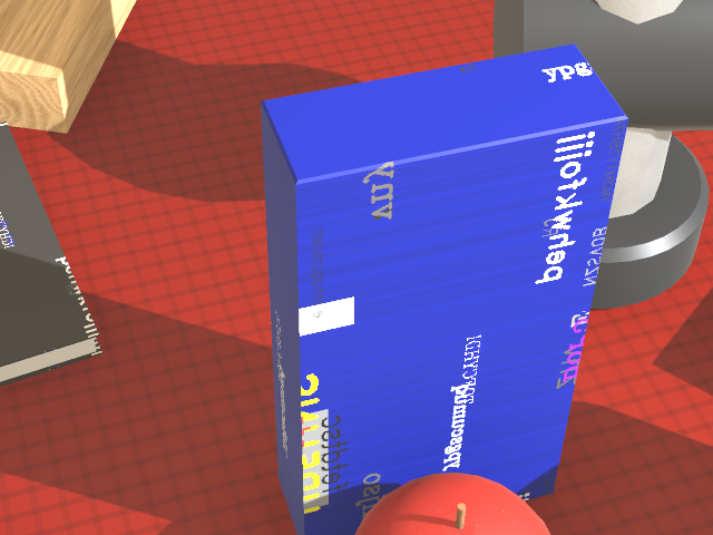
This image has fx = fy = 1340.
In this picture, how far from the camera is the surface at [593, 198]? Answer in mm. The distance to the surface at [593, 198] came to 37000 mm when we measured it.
Roughly 385 mm. The 37000 mm figure must have the wrong number or unit.

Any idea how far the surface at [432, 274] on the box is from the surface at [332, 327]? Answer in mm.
It comes to 33 mm.

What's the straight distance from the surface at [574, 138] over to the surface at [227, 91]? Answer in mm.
approx 321 mm

